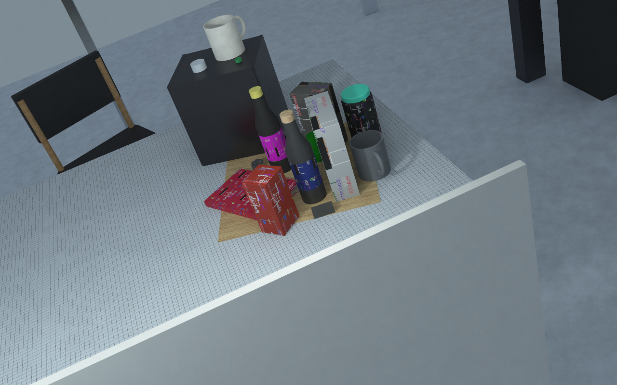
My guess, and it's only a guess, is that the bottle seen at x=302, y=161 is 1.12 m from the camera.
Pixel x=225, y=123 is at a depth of 1.75 m.
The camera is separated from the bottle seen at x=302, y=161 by 1.48 m.
